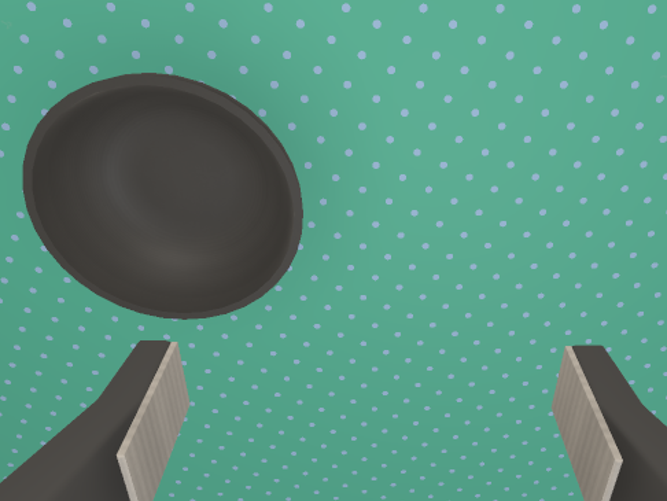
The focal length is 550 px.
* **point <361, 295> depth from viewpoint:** 23.6cm
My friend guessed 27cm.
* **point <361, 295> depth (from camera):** 23.6cm
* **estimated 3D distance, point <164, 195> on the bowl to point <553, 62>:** 14.9cm
